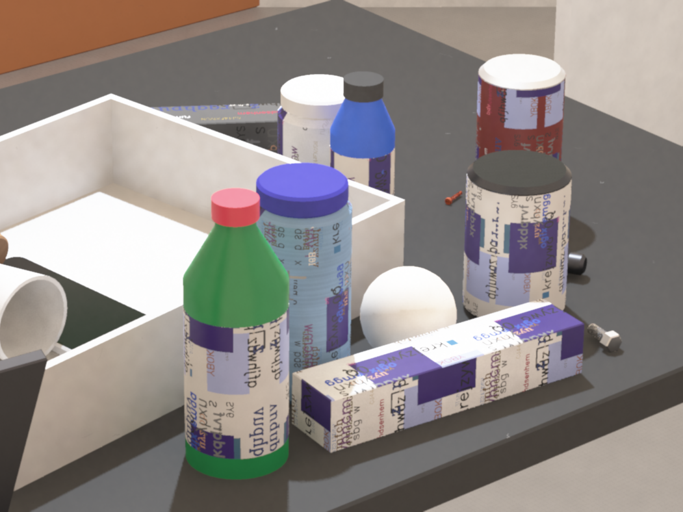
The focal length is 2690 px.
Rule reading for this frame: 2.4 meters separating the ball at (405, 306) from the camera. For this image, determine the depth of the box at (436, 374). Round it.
2.3 meters

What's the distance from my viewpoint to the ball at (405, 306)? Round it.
2.4 meters

